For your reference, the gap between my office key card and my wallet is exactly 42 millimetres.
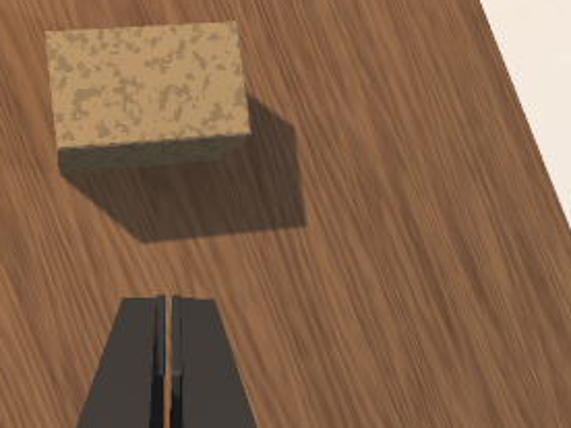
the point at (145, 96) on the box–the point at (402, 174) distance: 125 millimetres
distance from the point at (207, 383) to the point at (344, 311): 200 millimetres
